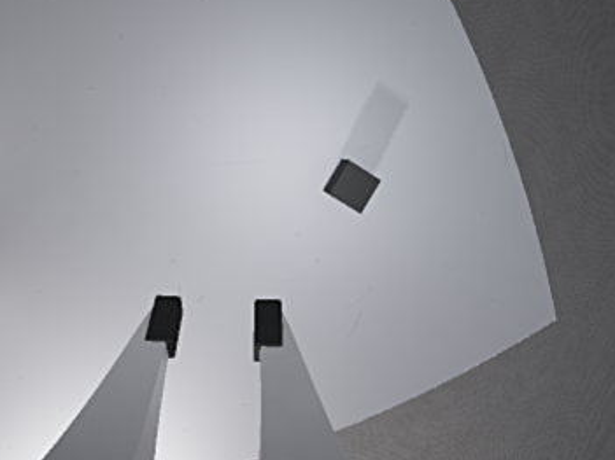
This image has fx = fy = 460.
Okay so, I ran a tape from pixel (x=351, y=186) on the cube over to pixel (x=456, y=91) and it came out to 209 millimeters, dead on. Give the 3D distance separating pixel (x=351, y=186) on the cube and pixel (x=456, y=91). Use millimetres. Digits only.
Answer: 209
